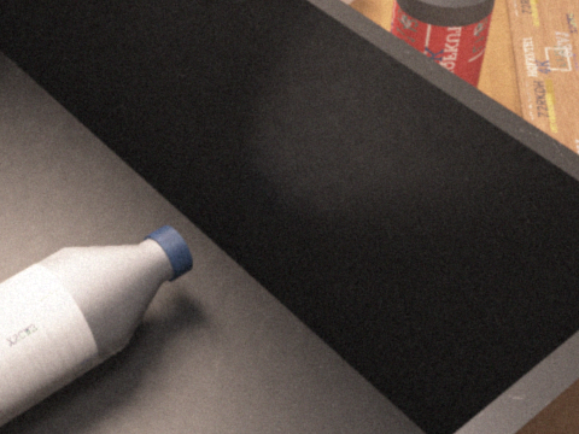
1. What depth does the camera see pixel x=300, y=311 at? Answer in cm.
Roughly 59.5 cm.
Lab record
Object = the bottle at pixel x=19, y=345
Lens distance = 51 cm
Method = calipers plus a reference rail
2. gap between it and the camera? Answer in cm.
51 cm.
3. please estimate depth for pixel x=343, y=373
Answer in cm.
Roughly 57.2 cm.
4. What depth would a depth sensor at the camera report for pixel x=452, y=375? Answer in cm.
Roughly 49.8 cm.
